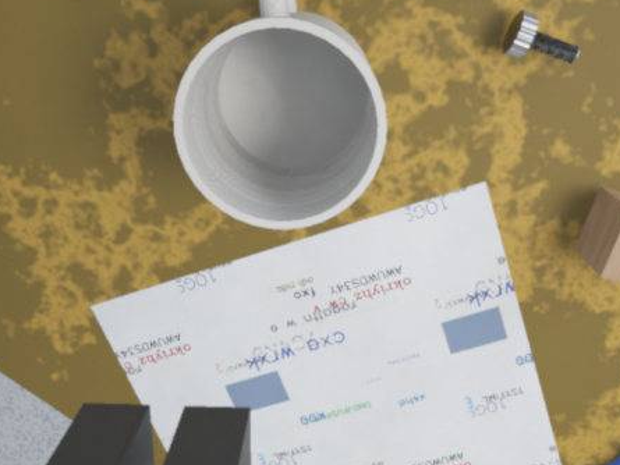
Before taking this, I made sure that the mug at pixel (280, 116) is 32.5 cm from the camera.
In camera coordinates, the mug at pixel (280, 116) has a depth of 32.5 cm.
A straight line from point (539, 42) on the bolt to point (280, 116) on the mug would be 13 cm long.
